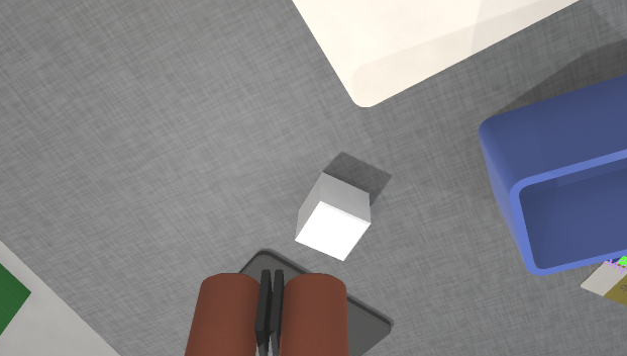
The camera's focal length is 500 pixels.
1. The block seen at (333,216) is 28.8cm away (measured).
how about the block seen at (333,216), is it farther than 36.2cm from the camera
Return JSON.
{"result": false}
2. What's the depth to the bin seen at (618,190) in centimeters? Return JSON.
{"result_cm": 28.3}
